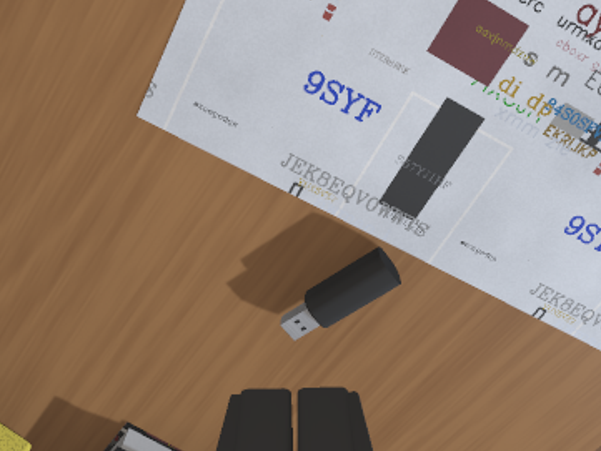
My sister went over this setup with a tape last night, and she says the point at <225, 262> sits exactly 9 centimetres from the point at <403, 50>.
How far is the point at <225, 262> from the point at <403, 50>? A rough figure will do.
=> 9 centimetres.
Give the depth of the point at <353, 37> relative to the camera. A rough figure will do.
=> 16 centimetres.
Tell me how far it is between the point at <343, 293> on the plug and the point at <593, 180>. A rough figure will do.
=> 9 centimetres.
